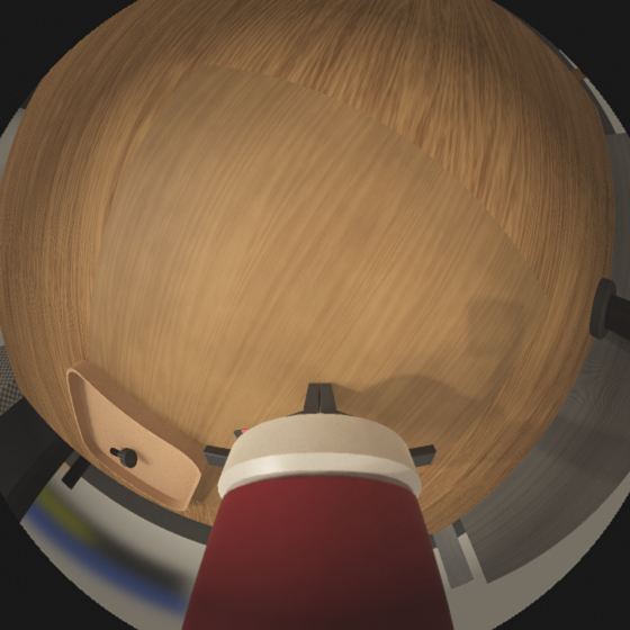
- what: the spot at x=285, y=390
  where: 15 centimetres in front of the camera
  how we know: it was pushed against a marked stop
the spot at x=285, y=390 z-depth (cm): 15
